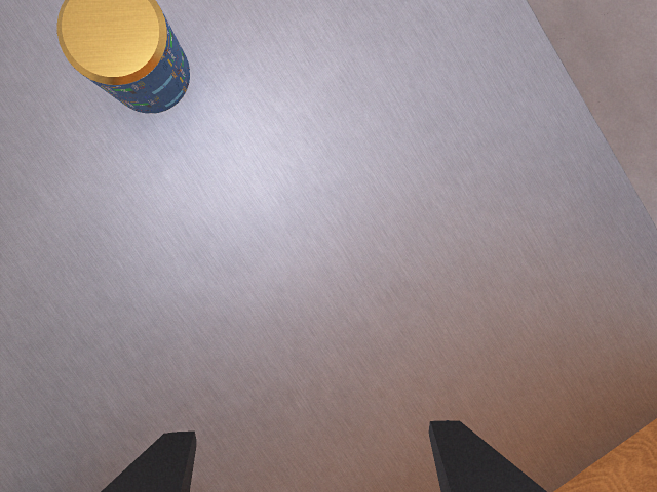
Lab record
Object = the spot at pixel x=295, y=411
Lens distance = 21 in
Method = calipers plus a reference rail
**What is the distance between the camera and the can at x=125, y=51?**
14.6 in.

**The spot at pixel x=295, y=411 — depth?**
The stated value is 21 in.

